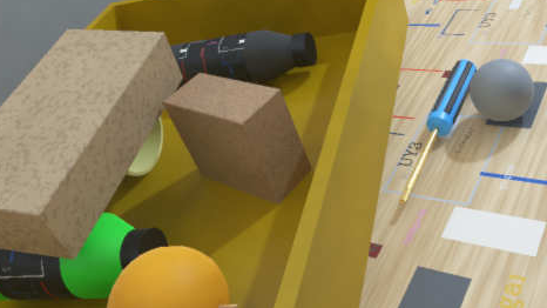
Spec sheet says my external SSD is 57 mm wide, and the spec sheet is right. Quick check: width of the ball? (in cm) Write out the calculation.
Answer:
Distance ~ 39.9 cm
Edge pixels: (470, 89), (533, 89)
Apparent span = 533 - 470 = 63 px
Focal length ~ 600 px
Real span = distance * apparent span / focal length = 39.9 * 63 / 600 = 4.2 cm
